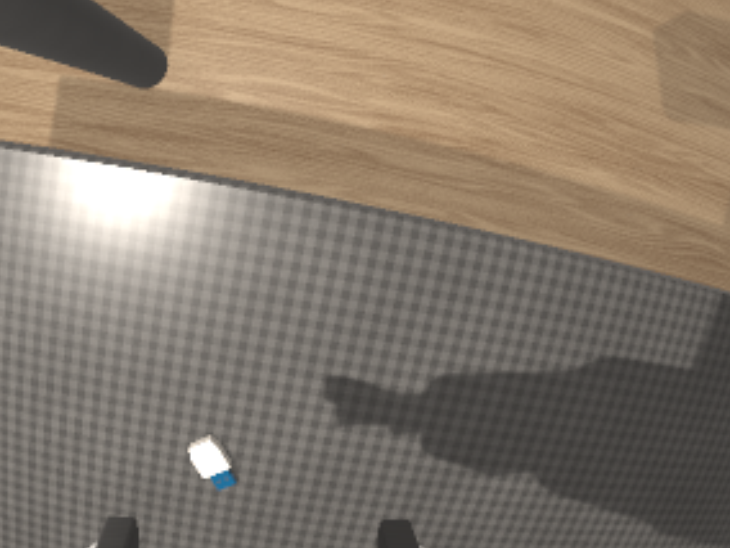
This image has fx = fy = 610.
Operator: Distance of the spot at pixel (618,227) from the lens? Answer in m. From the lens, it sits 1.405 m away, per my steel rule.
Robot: 1.405 m from the camera.
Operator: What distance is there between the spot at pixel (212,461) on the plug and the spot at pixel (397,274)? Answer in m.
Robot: 0.166 m
